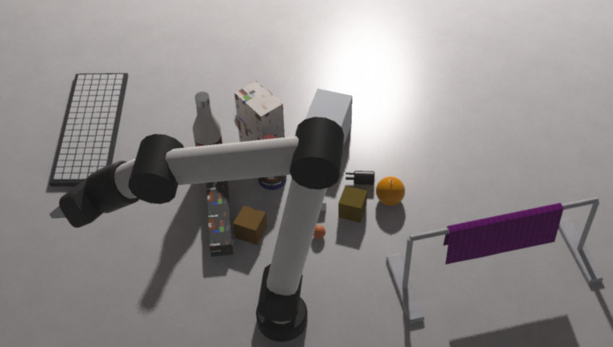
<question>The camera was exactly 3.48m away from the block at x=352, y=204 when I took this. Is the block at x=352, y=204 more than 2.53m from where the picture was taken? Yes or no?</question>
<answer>Yes.</answer>
